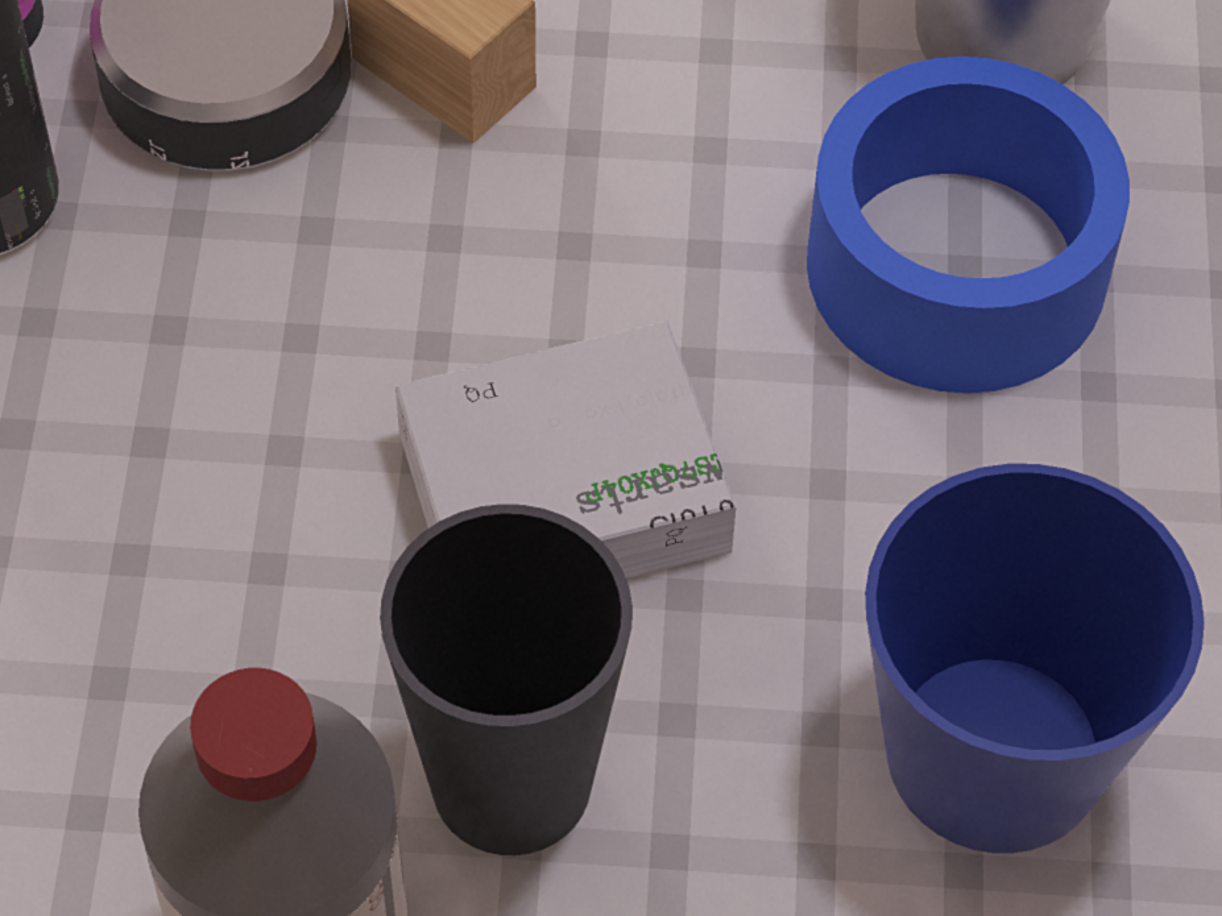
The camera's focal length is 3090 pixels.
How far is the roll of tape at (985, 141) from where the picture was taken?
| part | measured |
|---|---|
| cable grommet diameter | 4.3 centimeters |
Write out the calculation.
Physical size ≈ 9.5 cm
Endpoints: (814, 191), (1114, 258)
Apparent size = √((1114 - 814)² + (258 - 191)²) = 307 px
Distance = focal length × physical size / apparent size = 3090 × 9.5 / 307 = 95.6 cm
